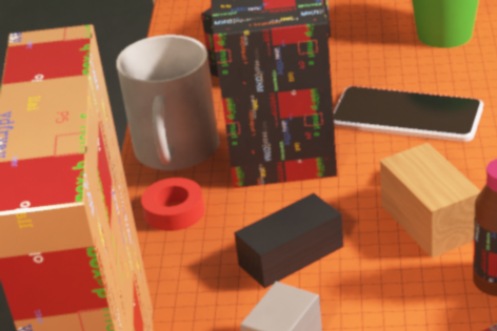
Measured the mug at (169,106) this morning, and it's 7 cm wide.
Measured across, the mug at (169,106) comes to 7 cm.
